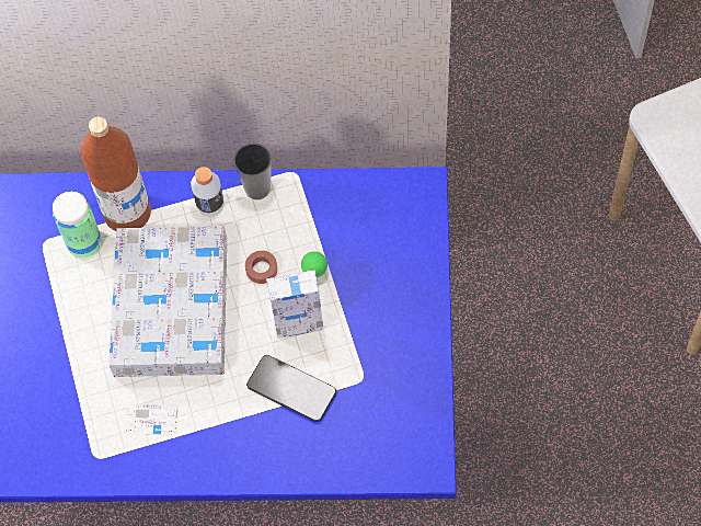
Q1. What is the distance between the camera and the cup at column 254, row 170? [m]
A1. 2.98 metres

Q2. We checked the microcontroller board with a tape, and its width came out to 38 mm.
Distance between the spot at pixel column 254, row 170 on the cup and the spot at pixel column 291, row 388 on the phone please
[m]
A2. 0.43 metres

